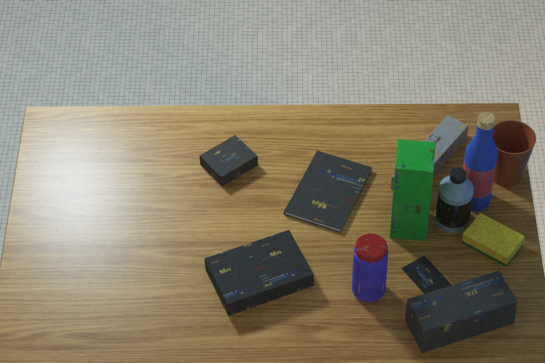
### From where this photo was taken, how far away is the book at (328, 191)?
2.75 metres.

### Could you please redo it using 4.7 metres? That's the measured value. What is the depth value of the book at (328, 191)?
4.7 metres.

